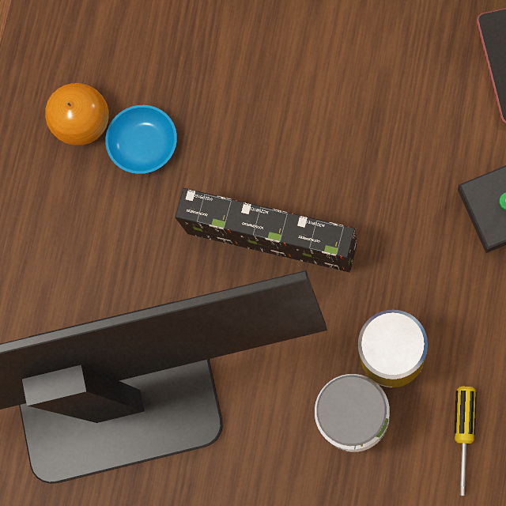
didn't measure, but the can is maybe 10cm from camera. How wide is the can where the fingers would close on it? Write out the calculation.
Depth ≈ 128.1 cm
Opposite edges: (358, 348), (427, 348)
Apparent size = 427 − 358 = 69 px
Focal length ≈ 1210 px
Actual size = depth × apparent size ÷ focal length = 128.1 × 69 ÷ 1210 = 7.3 cm
